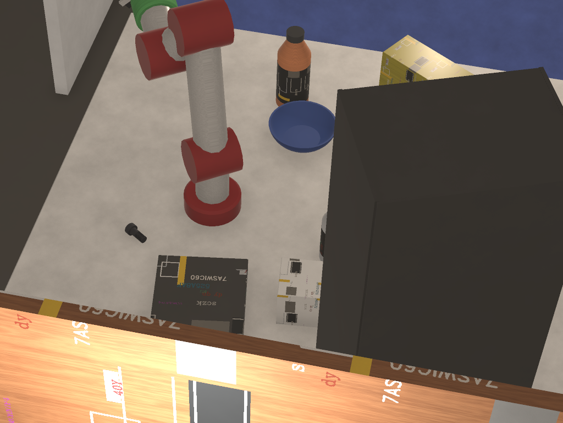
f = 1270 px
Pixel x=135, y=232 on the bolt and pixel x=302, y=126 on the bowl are 0.37 m apart.
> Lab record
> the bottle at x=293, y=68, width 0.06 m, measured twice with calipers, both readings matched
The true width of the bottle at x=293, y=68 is 0.06 m.
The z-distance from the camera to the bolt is 2.15 m.
